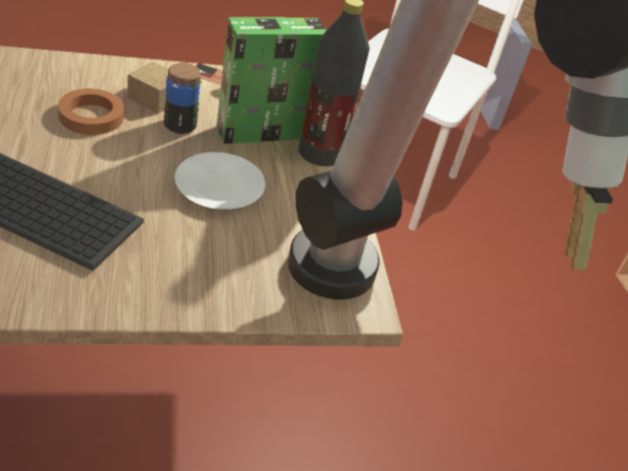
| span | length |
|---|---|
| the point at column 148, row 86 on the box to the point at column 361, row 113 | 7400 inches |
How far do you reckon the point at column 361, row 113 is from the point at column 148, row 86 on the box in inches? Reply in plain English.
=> 7400 inches can't be right. It looks like about 23.4 inches.
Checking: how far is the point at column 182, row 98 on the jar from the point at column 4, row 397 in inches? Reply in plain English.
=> Straight line: 39.5 inches.
